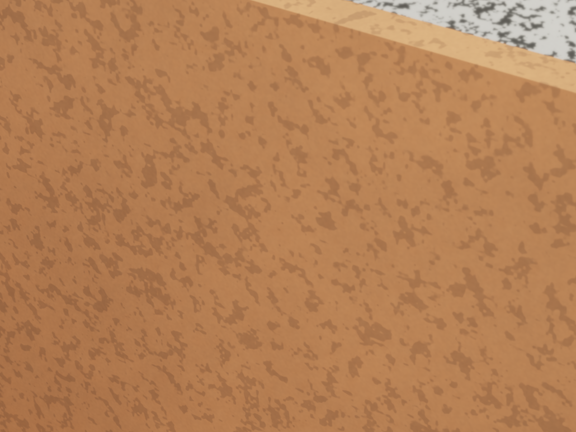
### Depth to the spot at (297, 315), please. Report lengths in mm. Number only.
265

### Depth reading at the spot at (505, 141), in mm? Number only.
219

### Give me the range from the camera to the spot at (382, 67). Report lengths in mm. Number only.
225

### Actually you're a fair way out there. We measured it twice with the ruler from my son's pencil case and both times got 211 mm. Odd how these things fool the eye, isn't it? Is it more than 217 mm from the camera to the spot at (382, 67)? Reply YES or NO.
NO

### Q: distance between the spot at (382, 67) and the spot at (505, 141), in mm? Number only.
20

